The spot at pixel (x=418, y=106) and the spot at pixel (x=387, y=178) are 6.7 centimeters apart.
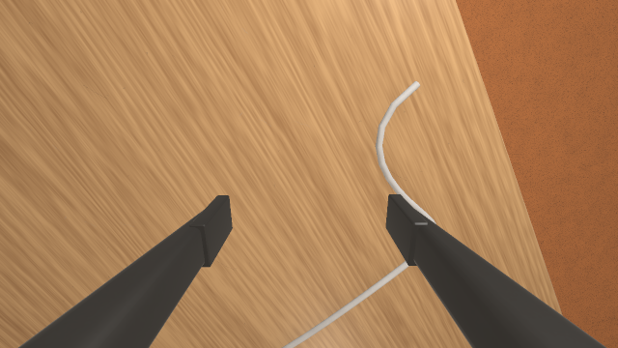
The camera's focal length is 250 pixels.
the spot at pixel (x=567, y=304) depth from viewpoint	125.7 centimeters
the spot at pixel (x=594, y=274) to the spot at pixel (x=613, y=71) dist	92.9 centimeters
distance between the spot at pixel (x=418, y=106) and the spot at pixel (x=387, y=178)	6.7 centimeters
